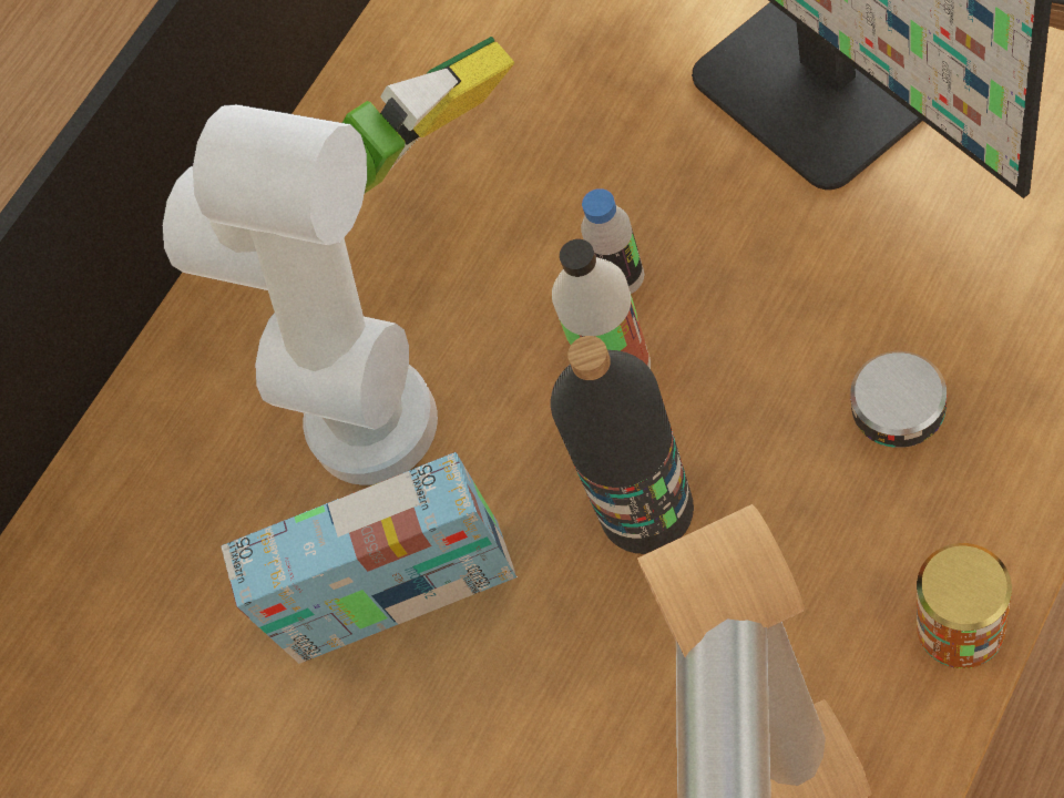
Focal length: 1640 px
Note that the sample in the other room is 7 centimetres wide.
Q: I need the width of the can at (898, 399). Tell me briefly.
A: Width-wise, the can at (898, 399) comes in at 8 centimetres.
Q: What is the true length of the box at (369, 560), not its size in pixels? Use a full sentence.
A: The longest visible dimension of the box at (369, 560) is 23 centimetres.
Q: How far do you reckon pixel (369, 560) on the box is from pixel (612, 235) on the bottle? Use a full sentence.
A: The direct distance between pixel (369, 560) on the box and pixel (612, 235) on the bottle works out to 39 centimetres.
